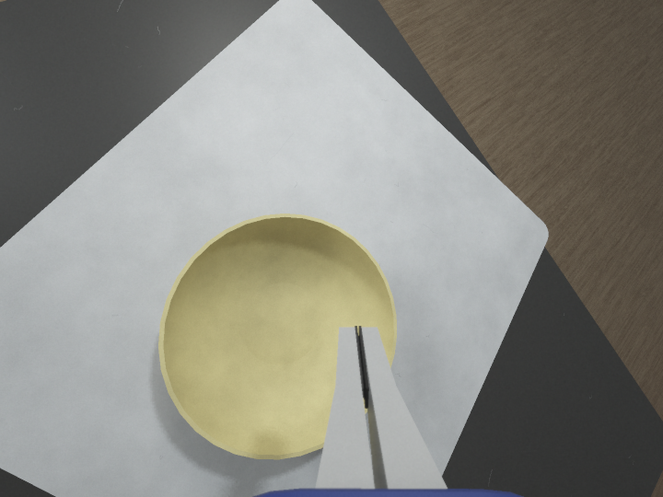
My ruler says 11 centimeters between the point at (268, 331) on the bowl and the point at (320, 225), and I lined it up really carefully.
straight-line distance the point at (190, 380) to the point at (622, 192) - 235 centimeters
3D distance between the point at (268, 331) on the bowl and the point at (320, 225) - 11 centimeters
